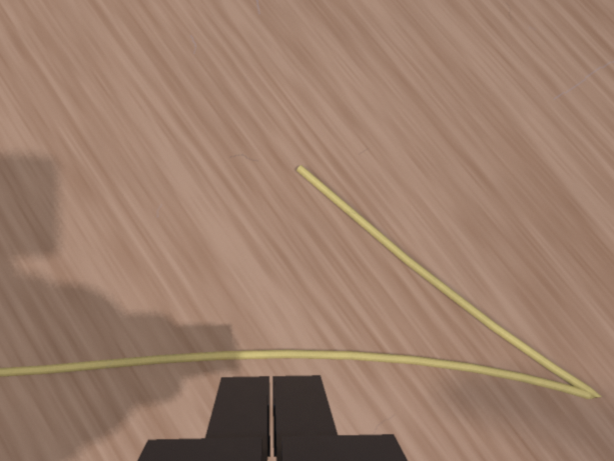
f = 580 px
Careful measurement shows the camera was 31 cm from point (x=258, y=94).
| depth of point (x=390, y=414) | 26.6 cm. |
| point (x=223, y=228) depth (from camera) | 28.6 cm. |
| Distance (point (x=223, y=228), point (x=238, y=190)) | 2.1 cm. |
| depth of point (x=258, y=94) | 31 cm. |
